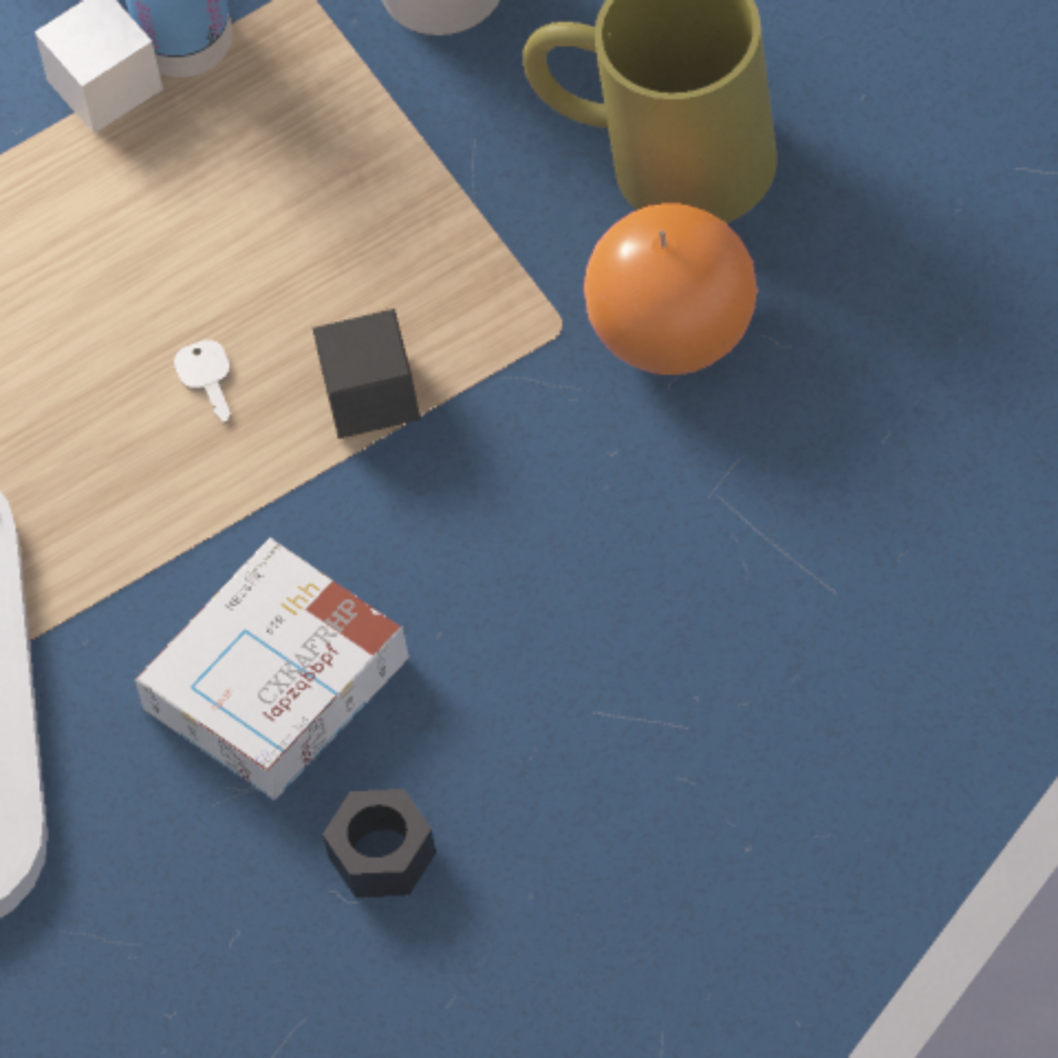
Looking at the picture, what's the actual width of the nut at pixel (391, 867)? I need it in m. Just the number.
0.04
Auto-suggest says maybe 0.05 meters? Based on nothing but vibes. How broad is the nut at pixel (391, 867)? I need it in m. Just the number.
0.04
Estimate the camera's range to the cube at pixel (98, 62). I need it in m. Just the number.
3.57
